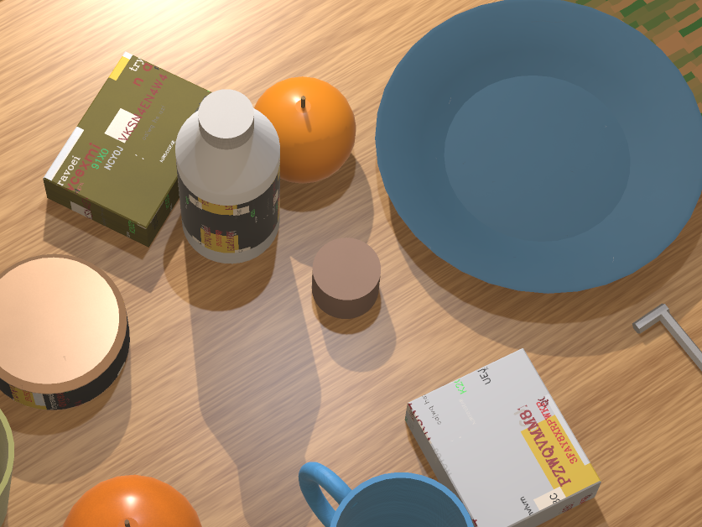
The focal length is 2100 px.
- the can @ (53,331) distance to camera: 1176 millimetres
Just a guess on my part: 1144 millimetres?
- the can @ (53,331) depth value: 1176 millimetres
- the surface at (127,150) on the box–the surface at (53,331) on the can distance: 124 millimetres
